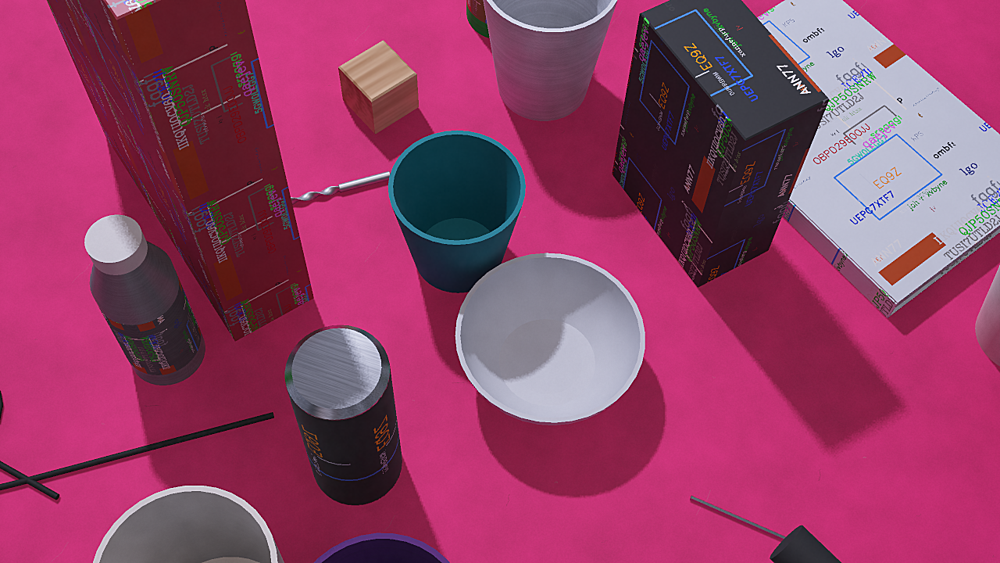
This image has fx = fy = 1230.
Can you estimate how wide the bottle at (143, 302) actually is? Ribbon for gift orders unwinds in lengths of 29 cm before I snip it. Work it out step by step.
Depth ≈ 68.7 cm
Endpoints: (104, 318), (179, 281)
Apparent size = √((179 - 104)² + (318 - 281)²) = 84 px
Physical size = depth · apparent size / focal length = 68.7 · 84 / 1230 = 4.7 cm
